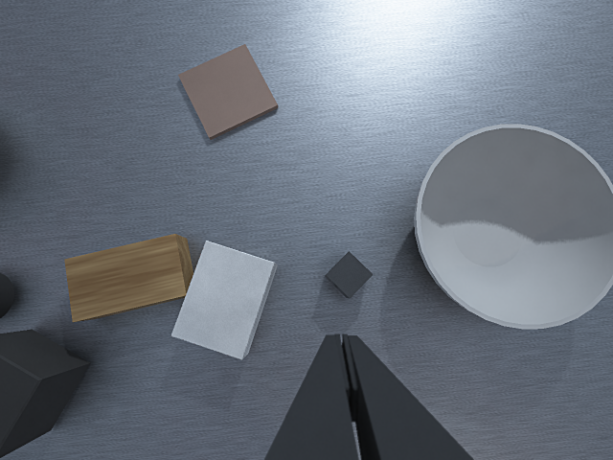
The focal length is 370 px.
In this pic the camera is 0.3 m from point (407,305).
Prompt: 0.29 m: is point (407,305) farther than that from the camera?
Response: yes

